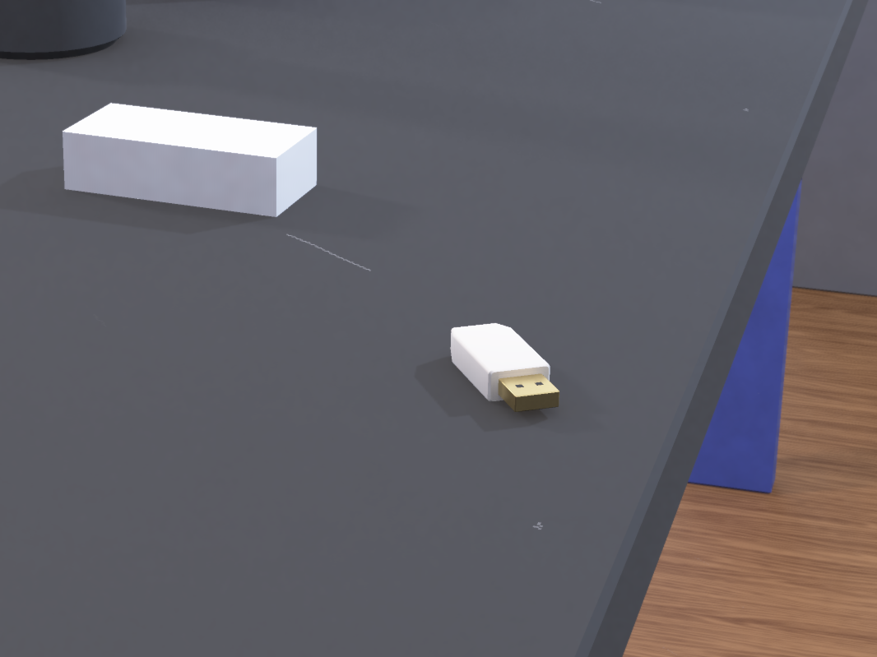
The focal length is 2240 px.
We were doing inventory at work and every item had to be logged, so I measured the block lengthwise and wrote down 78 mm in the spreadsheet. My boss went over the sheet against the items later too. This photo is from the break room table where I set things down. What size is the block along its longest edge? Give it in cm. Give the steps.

True span = 7.8 cm (your figure)
No estimate is needed, so the answer is 7.8 cm.
